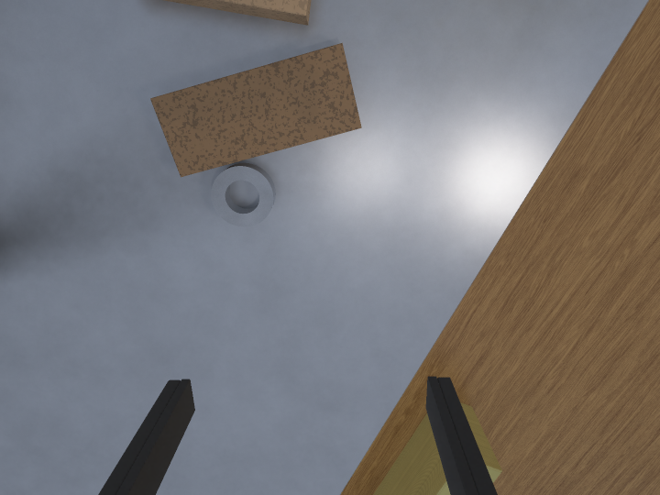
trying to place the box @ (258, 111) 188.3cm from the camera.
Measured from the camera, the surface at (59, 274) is 43.2cm away.
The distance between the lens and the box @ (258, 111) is 35.4cm.
